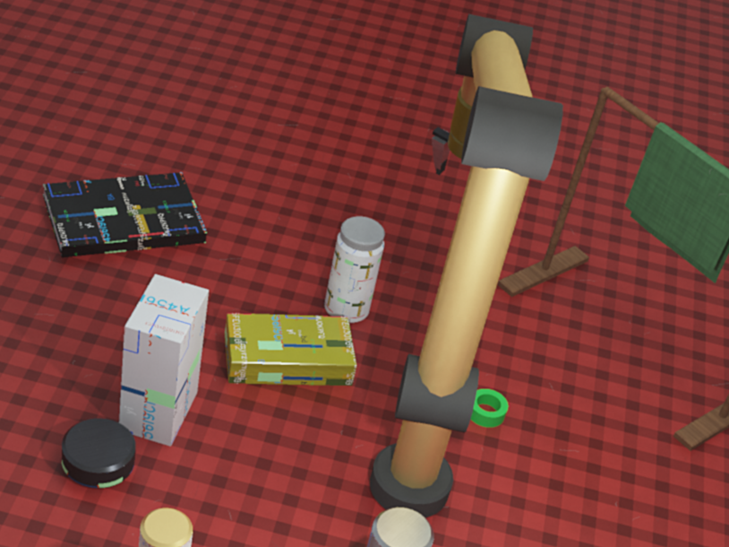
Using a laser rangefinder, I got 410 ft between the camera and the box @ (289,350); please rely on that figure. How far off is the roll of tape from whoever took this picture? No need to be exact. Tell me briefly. The roll of tape sits about 6 ft away.
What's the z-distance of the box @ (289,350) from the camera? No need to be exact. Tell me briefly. I think there's been a mix-up: it looks like 6 ft, not 410 ft.
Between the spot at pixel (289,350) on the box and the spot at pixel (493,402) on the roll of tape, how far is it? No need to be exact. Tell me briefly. approx 1 ft
